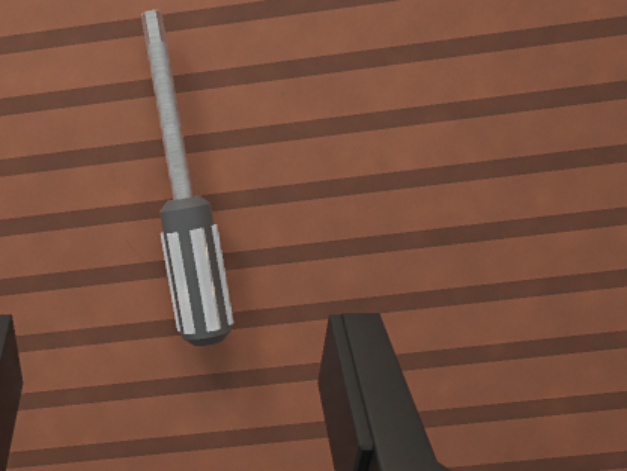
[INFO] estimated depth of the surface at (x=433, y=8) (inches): 10
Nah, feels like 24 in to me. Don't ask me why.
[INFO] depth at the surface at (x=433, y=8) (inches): 10
